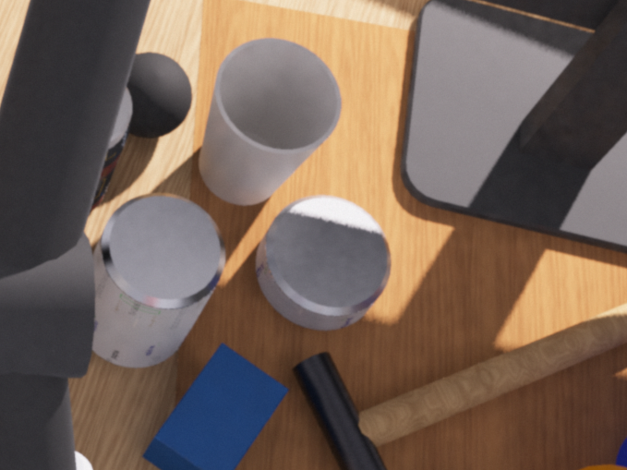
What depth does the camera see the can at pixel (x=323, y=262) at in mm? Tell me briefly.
About 1177 millimetres from the camera.

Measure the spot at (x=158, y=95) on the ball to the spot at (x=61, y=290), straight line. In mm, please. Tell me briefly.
About 557 millimetres.

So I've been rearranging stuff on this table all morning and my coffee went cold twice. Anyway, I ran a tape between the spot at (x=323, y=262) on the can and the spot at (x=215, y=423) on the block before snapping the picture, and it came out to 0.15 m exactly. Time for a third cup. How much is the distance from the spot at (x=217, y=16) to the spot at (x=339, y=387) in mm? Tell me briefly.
Straight line: 315 millimetres.

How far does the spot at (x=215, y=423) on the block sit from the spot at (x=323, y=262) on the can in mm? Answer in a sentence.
It comes to 150 millimetres.

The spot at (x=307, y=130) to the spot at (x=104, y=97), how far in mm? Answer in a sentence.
It comes to 621 millimetres.

